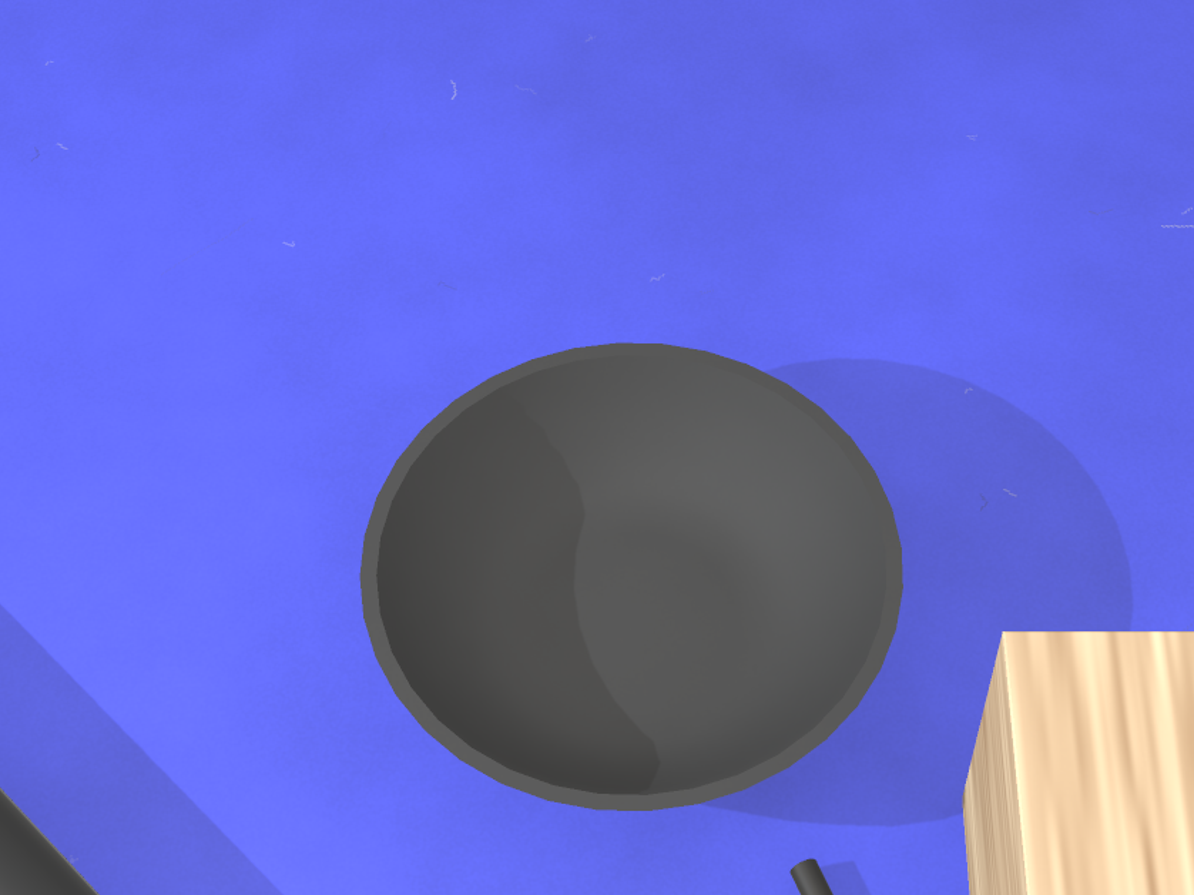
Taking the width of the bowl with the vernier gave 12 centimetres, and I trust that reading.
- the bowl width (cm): 12
